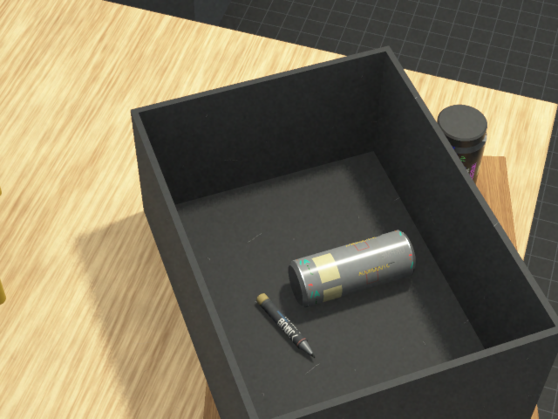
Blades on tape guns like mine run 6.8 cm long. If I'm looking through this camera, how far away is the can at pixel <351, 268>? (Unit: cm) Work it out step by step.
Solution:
True size: about 5.2 cm
Opposite edges: (345, 245), (359, 291)
Apparent size = sqrt((359 - 345)^2 + (291 - 245)^2) = 48 px
Focal length: about 1090 px
Distance = focal length * true size / apparent size = 1090 * 5.2 / 48 = 118.1 cm
